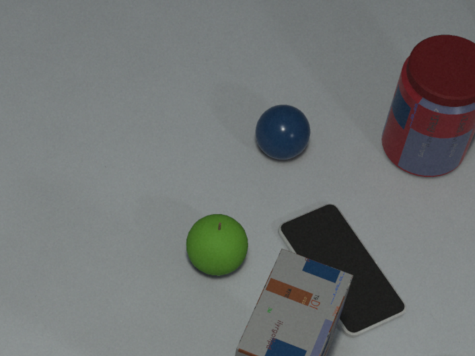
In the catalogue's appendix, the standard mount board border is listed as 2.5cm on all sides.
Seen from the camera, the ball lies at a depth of 129cm.
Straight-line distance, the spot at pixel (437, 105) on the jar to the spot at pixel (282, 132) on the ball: 16cm.
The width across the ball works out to 6cm.
